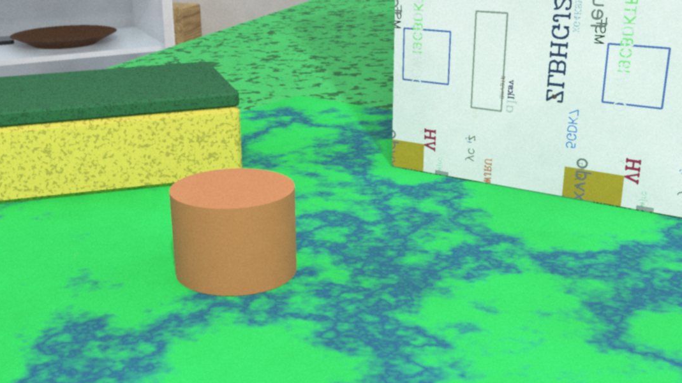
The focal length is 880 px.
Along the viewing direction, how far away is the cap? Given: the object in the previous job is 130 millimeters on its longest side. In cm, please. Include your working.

Physical size ≈ 3.7 cm
Endpoints: (173, 236), (295, 227)
Size in pixels = √((295 − 173)² + (236 − 227)²) = 122 px
Distance = focal length × physical size / size in pixels = 880 × 3.7 / 122 = 26.7 cm
